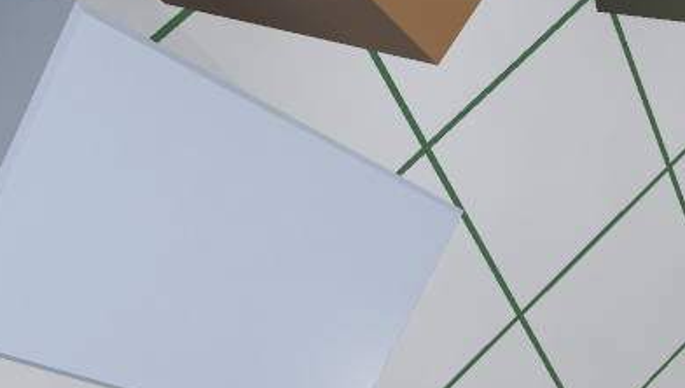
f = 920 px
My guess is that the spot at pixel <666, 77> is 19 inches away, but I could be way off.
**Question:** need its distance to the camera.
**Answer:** Around 7.9 inches.

